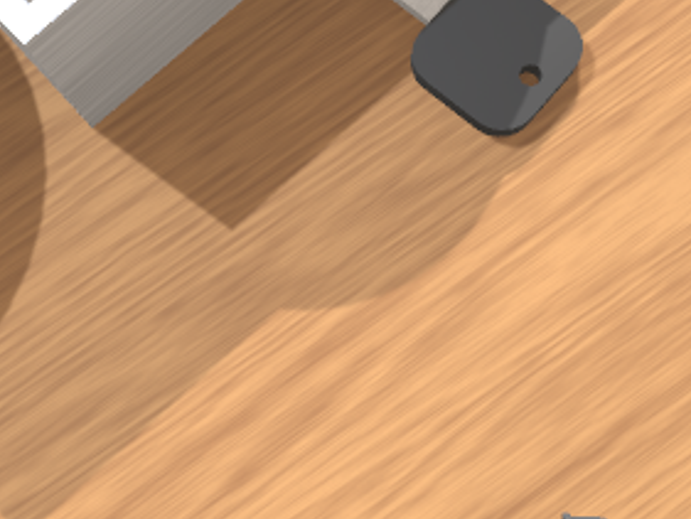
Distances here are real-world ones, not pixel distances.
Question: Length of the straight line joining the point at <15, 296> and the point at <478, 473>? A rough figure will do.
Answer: Around 3 inches.

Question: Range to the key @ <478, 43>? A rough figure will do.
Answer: Around 6 inches.

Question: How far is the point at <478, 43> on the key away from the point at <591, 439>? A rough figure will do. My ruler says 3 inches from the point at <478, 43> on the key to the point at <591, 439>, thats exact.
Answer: 3 inches.

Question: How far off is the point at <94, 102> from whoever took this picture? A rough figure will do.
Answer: Around 6 inches.

